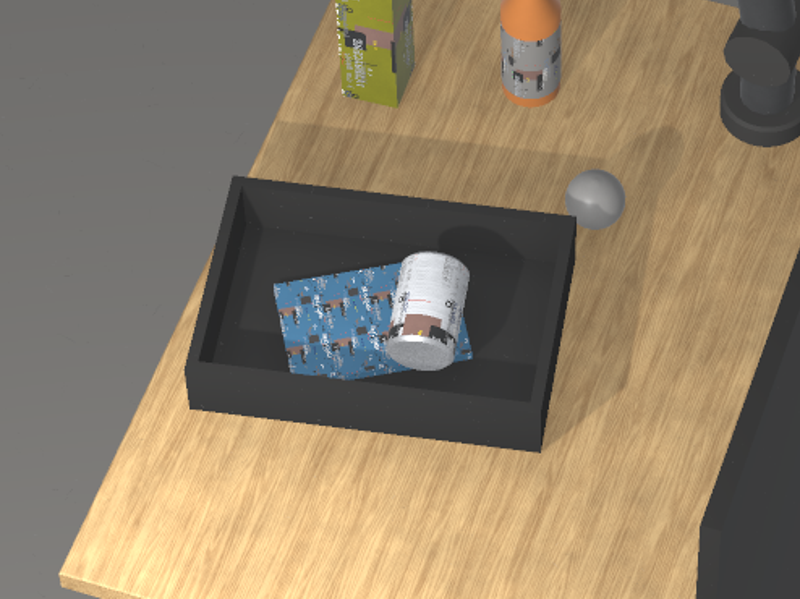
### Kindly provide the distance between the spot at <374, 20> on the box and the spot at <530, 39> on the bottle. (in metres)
Estimated: 0.17 metres.

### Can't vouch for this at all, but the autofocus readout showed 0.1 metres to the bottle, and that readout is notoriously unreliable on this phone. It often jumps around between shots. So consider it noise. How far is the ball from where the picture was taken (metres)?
The camera is 4.11 metres from the ball.

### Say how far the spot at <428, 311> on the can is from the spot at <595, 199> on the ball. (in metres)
Estimated: 0.25 metres.

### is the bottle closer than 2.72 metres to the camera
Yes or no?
No

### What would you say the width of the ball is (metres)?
0.06 metres wide.

